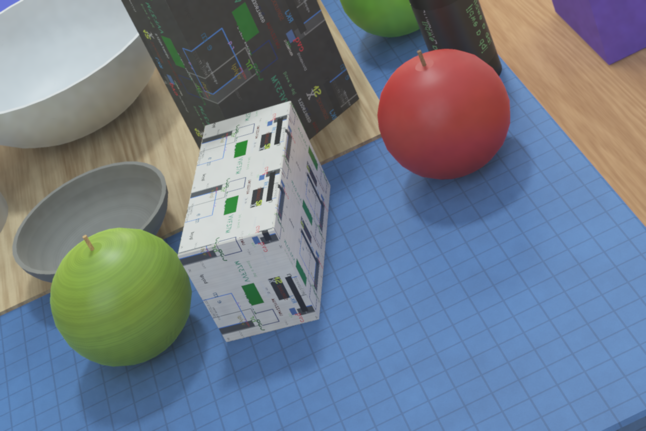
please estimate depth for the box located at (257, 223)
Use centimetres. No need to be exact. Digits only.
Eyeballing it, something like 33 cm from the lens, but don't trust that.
79

